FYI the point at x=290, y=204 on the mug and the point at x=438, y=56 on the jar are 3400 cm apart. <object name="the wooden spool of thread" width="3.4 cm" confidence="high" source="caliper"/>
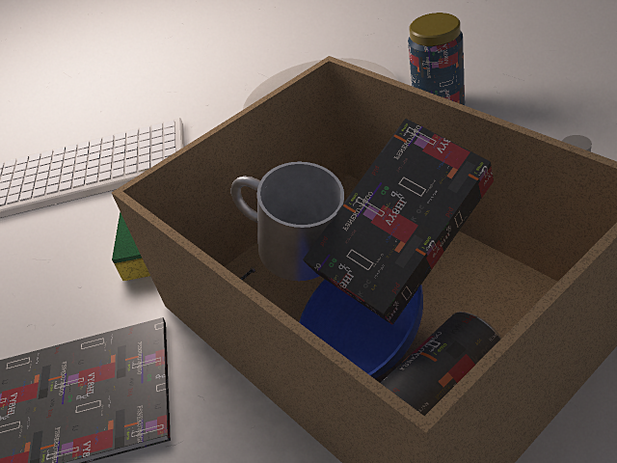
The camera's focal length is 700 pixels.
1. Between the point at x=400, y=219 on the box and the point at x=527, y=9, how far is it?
approx 70.4 cm
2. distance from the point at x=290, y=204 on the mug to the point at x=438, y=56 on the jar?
About 32.1 cm, going by the photo. Is 3400 cm a typo?
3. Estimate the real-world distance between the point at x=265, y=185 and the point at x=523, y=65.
The distance is about 55 cm.
